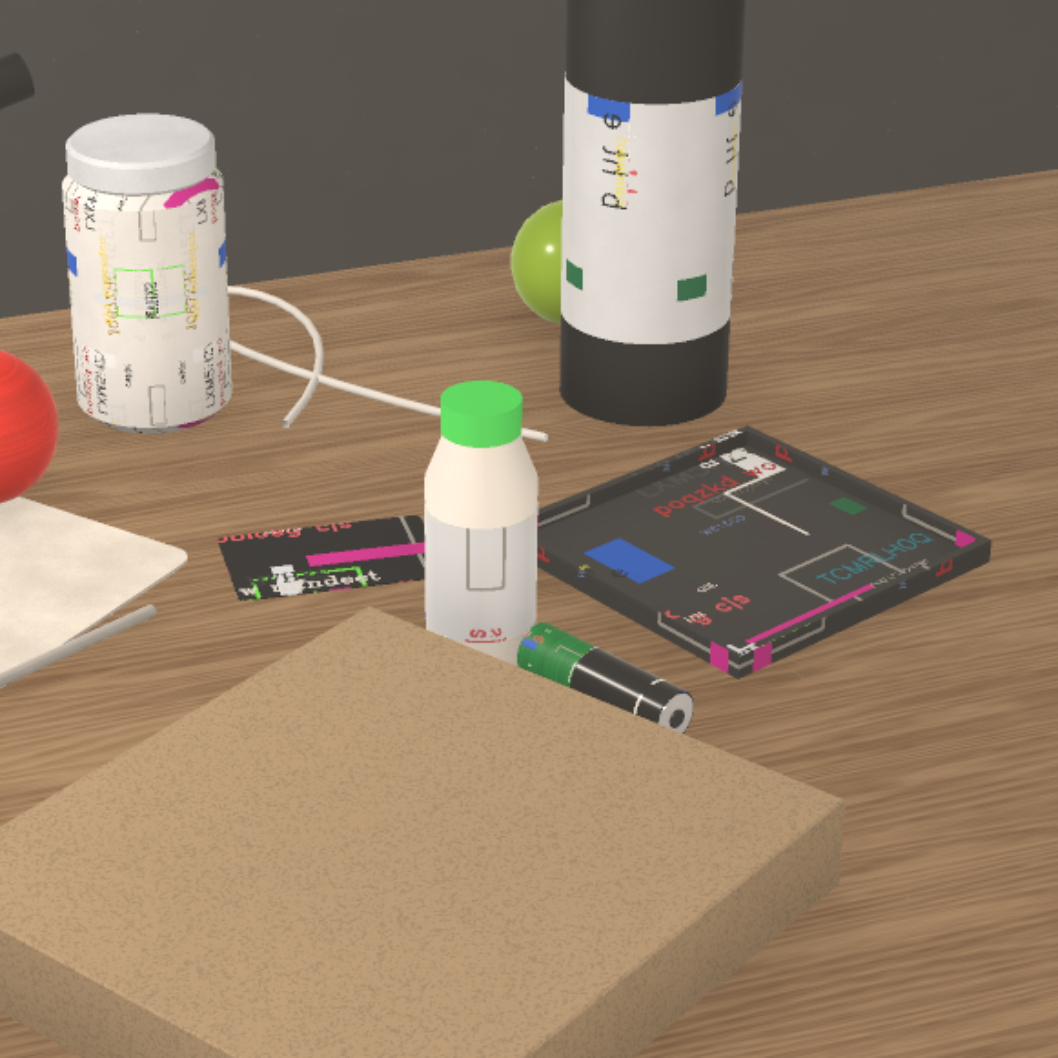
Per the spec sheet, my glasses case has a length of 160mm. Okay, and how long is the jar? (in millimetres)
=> 139mm.
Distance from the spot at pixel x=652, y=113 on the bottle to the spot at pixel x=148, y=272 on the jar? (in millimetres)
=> 225mm.
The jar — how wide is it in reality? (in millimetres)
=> 68mm.
